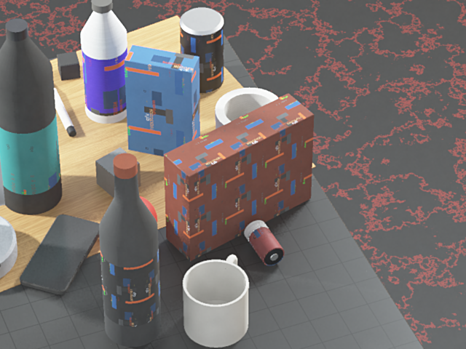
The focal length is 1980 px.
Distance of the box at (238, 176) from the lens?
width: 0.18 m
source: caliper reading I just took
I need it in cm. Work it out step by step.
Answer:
Real size = 18.0 cm (from the question)
Opposite edges: (165, 213), (312, 140)
Apparent size = √((312 − 165)² + (213 − 140)²) = 164 px
Distance from the camera = focal length × real size / apparent size = 1980 × 18.0 / 164 = 217.3 cm
